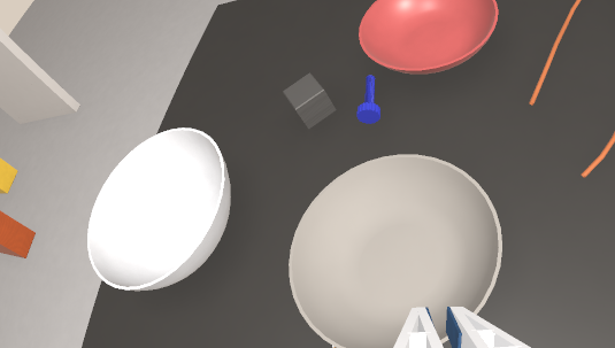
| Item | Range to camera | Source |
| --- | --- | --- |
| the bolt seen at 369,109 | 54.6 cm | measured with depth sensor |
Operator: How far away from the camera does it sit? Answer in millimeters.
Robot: 546 millimetres.
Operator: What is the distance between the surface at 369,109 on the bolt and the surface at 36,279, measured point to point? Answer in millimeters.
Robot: Around 2338 millimetres.
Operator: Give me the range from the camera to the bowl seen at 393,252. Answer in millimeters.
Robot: Around 466 millimetres.
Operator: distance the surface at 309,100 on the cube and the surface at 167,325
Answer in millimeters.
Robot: Around 322 millimetres.
